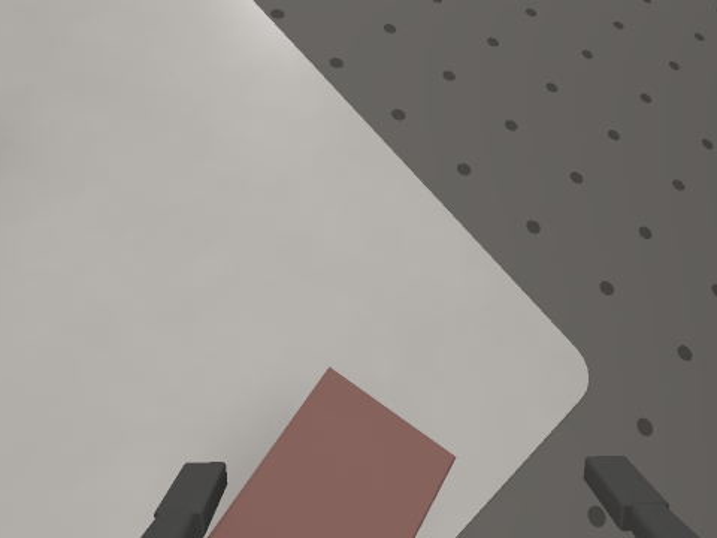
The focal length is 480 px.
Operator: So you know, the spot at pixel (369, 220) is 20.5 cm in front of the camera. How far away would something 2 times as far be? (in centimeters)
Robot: 41 cm
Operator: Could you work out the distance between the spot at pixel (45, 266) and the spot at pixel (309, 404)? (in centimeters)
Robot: 12.9 cm
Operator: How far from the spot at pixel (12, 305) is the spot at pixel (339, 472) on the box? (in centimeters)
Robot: 13.8 cm
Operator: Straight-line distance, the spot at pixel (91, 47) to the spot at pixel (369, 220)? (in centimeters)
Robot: 14.7 cm
